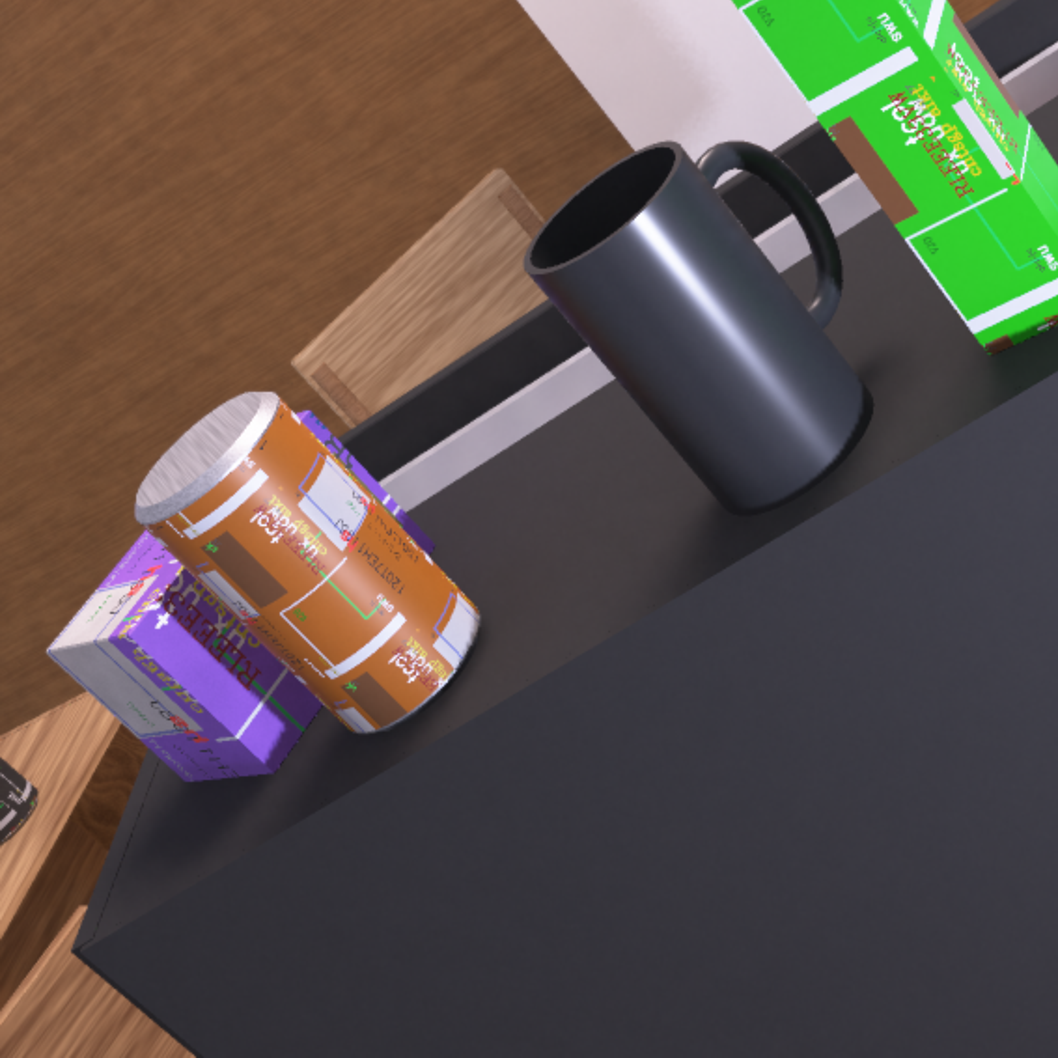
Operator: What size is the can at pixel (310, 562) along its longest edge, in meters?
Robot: 0.132m.
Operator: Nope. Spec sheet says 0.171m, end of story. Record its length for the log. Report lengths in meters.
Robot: 0.171m.
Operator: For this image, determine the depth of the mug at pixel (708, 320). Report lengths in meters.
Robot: 0.877m.
